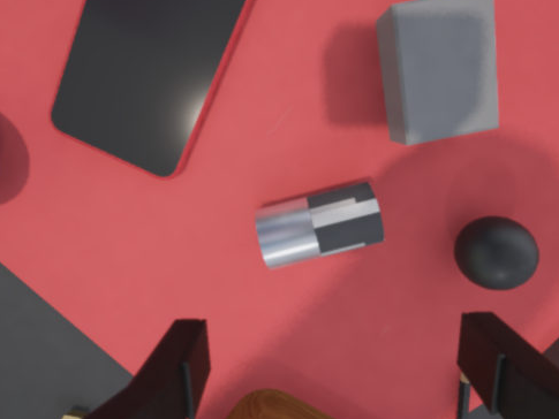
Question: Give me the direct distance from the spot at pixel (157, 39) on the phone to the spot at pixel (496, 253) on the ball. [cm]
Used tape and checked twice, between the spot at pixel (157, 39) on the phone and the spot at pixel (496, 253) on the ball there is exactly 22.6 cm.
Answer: 22.6 cm, going by the figure you gave.

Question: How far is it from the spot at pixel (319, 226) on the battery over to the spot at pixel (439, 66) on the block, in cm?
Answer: 10.3 cm

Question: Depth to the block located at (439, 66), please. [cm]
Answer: 17.2 cm.

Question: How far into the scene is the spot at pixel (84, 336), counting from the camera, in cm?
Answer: The camera is 26.5 cm from the spot at pixel (84, 336).

